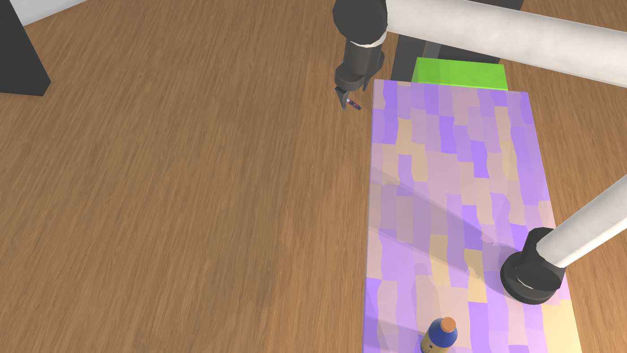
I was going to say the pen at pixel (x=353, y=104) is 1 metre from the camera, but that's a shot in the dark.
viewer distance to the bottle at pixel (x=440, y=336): 1.125 metres
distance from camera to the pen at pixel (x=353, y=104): 1.19 metres
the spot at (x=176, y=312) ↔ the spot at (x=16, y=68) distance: 1.413 metres
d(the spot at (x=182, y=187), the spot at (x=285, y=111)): 0.631 metres
